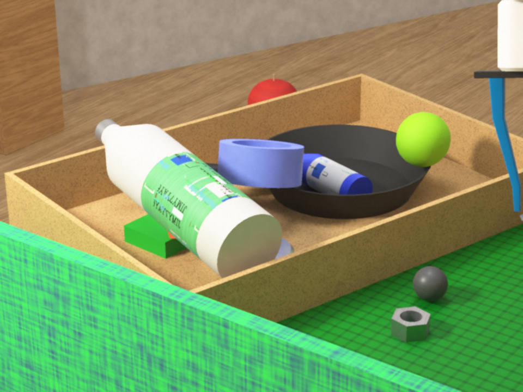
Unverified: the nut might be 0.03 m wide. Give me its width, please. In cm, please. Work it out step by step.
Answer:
Distance from the camera ~ 136.6 cm
Opposite edges: (391, 324), (429, 324)
Size in the image = 429 - 391 = 38 px
Focal length ~ 1260 px
Real size = distance from the camera * size in the image / focal length = 136.6 * 38 / 1260 = 4.1 cm
